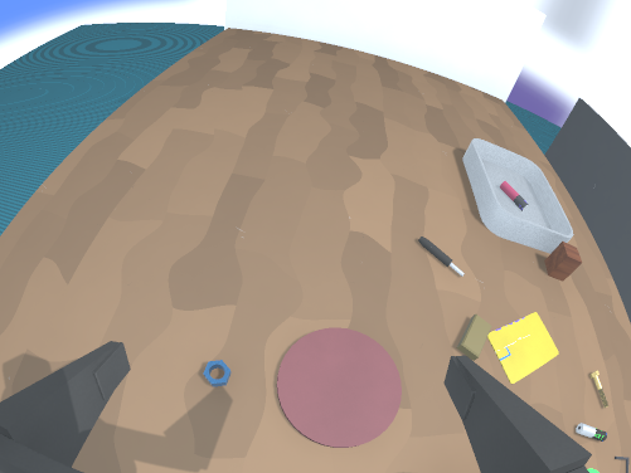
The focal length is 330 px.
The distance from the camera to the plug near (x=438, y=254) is 12.2 inches.
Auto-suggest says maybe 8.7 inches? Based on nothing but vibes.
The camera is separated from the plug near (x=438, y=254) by 12.2 inches.
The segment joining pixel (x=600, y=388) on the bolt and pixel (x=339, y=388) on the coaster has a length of 11.5 inches.
